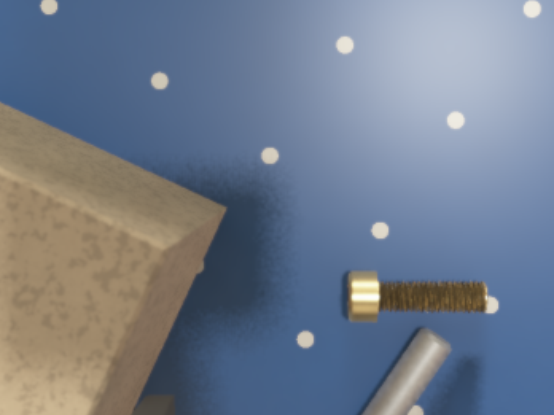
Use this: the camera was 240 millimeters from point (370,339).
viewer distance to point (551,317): 236 millimeters
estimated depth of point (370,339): 240 millimeters
